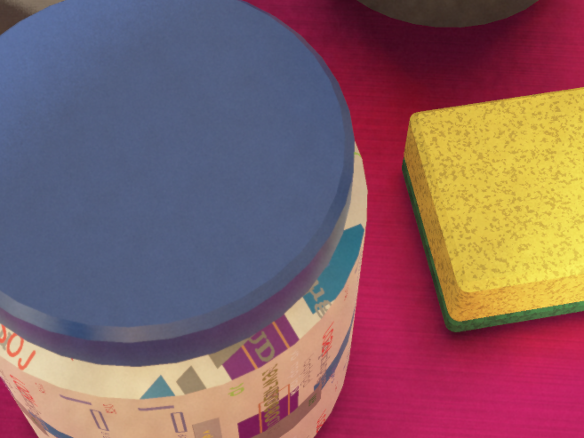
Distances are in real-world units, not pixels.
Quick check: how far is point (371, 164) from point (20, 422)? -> 12.4 centimeters
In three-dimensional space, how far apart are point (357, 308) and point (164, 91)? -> 10.6 centimeters
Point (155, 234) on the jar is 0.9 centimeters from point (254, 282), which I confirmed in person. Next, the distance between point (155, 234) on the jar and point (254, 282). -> 0.9 centimeters
